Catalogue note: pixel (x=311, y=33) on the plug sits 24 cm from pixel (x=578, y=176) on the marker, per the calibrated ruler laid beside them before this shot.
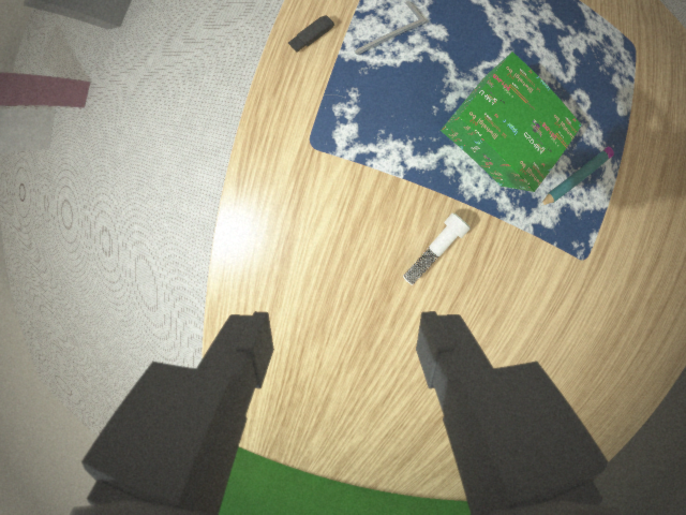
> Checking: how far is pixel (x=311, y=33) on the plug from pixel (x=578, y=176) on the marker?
24 cm
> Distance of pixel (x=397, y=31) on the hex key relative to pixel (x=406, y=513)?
56 cm
